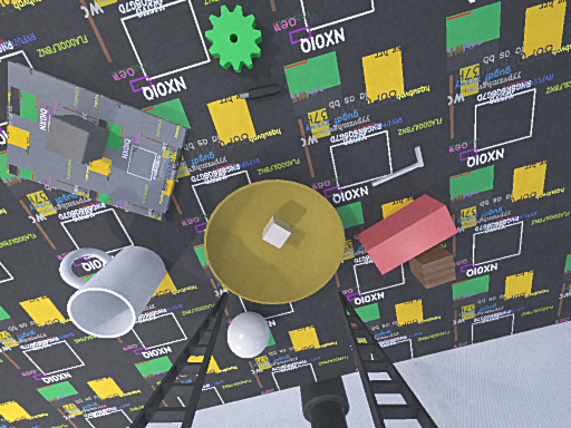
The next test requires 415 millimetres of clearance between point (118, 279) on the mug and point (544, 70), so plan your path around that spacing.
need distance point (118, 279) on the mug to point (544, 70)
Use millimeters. about 551 millimetres
